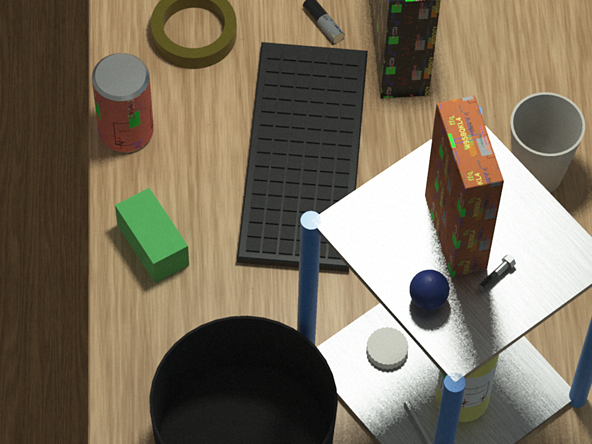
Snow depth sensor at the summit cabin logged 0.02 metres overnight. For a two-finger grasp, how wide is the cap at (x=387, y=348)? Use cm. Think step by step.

Distance from the camera ≈ 248.5 cm
Edge pixels: (366, 345), (408, 350)
Apparent span = √((408 − 366)² + (350 − 345)²) = 42 px
Focal length ≈ 2210 px
True span = distance from the camera × apparent span / focal length = 248.5 × 42 / 2210 = 4.7 cm
